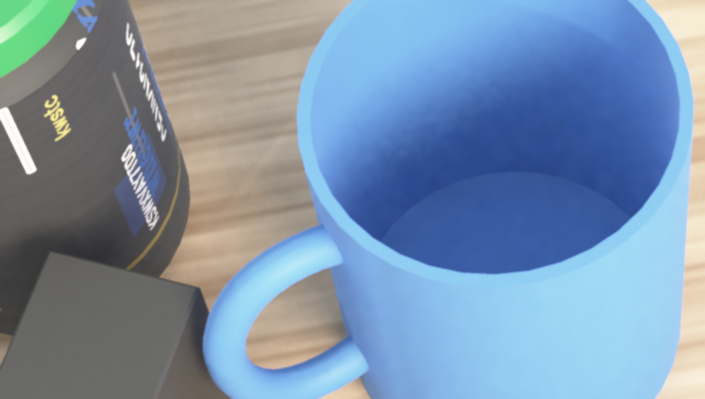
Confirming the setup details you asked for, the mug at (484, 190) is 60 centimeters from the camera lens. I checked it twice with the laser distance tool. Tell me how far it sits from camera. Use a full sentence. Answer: The mug at (484, 190) is at a depth of 60 centimeters.
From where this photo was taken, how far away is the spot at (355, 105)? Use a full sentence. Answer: The spot at (355, 105) is at a depth of 53.5 centimeters.
